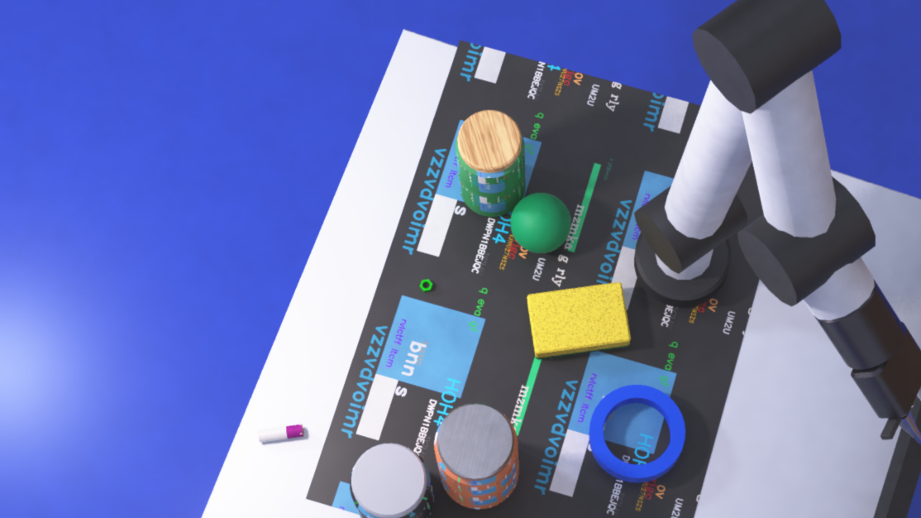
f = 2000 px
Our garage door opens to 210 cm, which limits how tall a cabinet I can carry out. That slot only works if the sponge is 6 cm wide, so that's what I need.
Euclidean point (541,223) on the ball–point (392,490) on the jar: 35 cm
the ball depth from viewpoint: 224 cm
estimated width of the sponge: 7 cm
